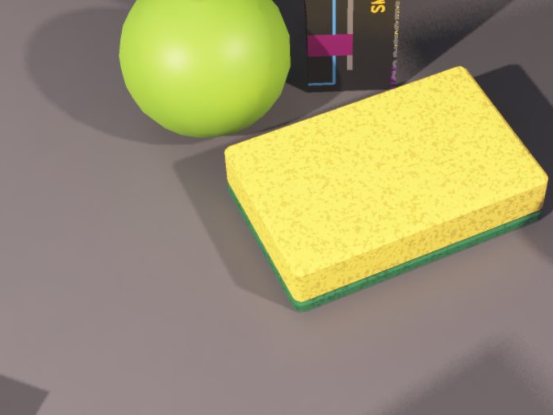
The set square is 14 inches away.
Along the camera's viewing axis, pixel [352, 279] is 20 inches out.
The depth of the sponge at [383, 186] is 20 inches.
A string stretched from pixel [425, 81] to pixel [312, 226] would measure 4 inches.
